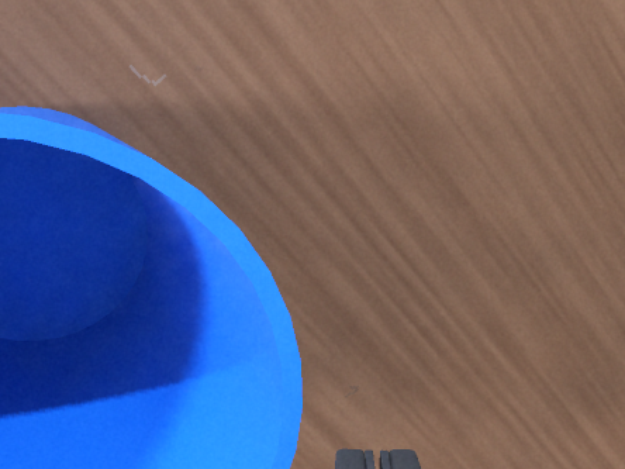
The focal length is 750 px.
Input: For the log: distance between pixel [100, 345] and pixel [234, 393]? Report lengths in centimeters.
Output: roughly 6.6 centimetres
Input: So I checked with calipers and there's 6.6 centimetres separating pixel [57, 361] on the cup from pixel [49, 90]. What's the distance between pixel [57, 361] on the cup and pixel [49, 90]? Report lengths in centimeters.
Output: 6.6 centimetres
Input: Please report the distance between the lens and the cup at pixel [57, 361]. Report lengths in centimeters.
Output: roughly 18.6 centimetres
